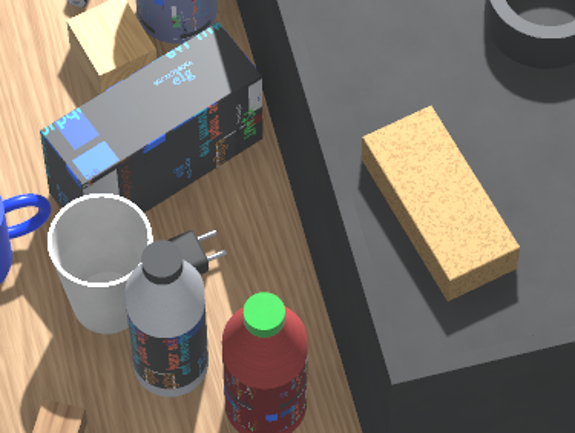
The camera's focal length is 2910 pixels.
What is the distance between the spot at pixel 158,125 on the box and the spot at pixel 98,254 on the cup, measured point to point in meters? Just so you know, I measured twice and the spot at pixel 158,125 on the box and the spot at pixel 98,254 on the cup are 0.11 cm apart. I think there's been a mix-up: it looks like 0.11 m, not 0.11 cm.
